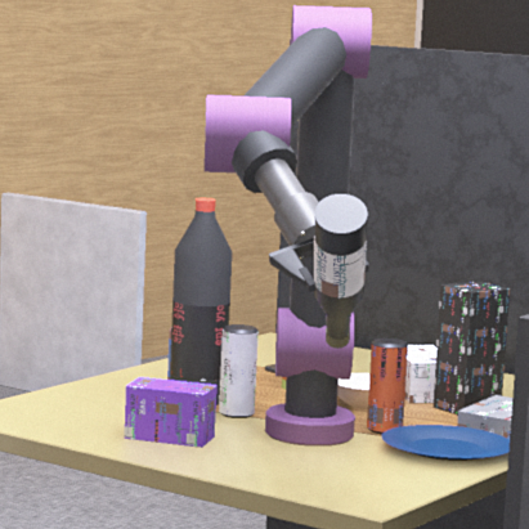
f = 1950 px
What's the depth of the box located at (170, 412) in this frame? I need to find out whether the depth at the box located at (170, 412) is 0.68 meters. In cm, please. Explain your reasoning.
Physical size ≈ 12.5 cm
Edges: (125, 407), (214, 416)
Size in pixels = √((214 - 125)² + (416 - 407)²) = 89 px
Distance from the camera = focal length × physical size / size in pixels = 1950 × 12.5 / 89 = 273.9 cm
